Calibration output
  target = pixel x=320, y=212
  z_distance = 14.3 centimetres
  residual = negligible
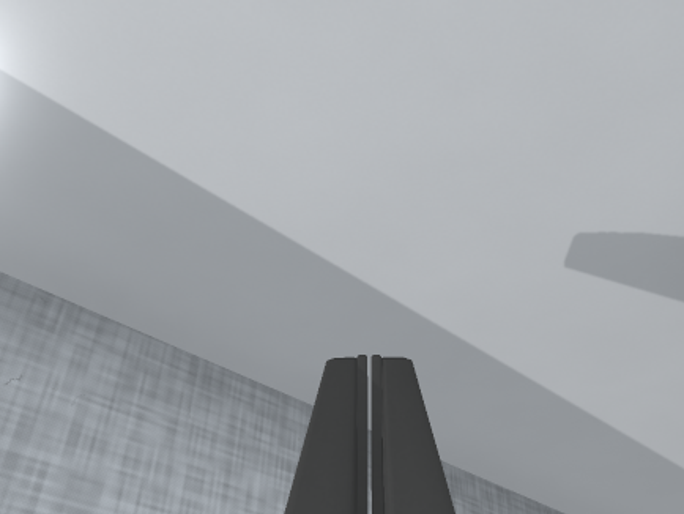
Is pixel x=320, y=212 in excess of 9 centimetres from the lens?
yes
